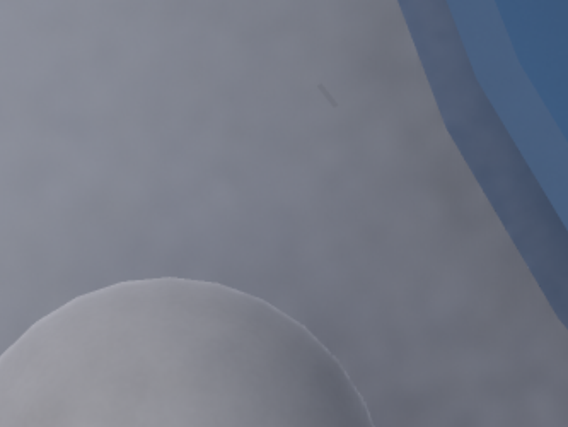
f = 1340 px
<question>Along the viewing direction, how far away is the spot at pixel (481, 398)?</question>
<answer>16 cm</answer>
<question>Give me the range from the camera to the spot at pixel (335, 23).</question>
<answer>16.6 cm</answer>
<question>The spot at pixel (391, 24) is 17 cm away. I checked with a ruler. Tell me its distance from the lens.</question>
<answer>17 cm</answer>
